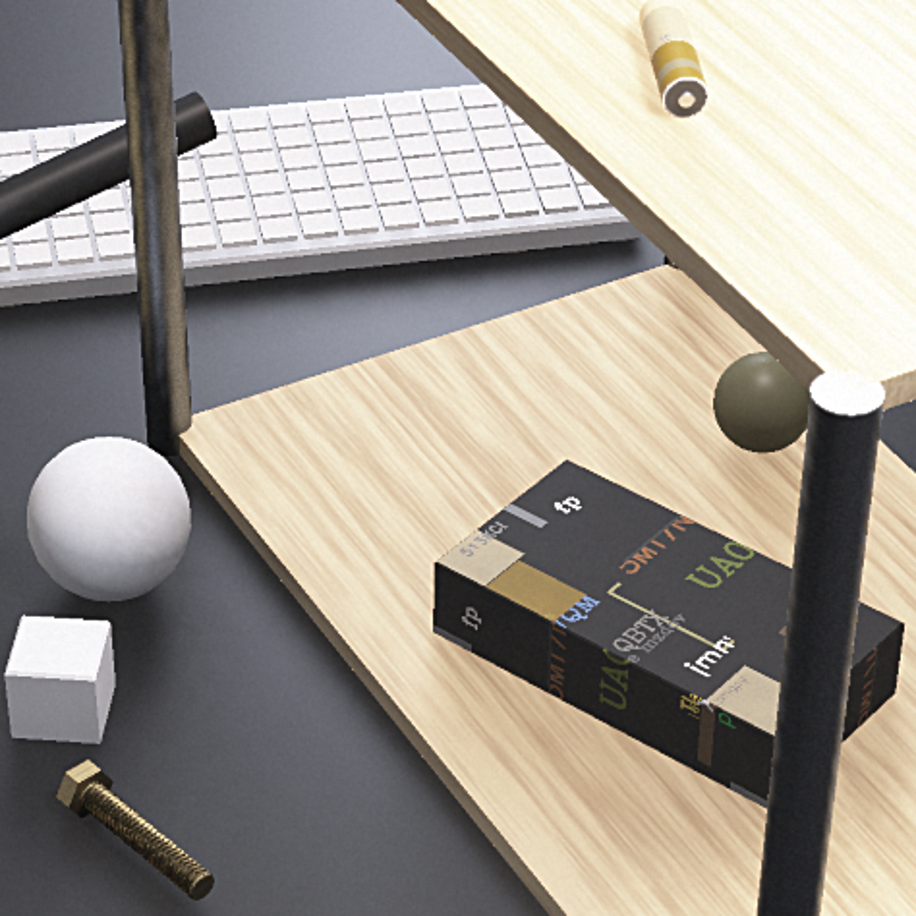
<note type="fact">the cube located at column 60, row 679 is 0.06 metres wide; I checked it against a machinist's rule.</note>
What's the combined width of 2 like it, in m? 0.12 metres
